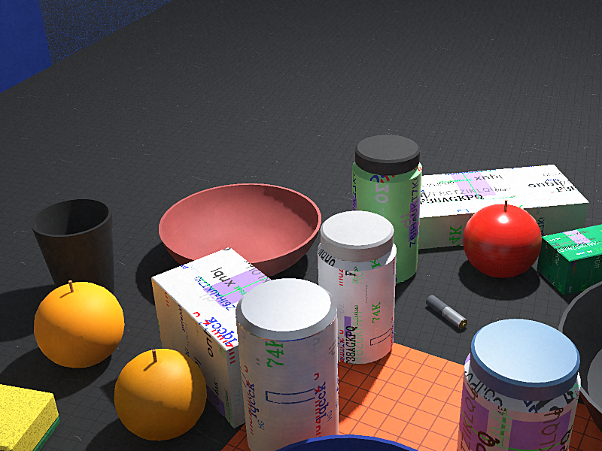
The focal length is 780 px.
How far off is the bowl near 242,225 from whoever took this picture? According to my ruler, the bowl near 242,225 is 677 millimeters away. 677 millimeters
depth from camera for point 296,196 664 millimeters
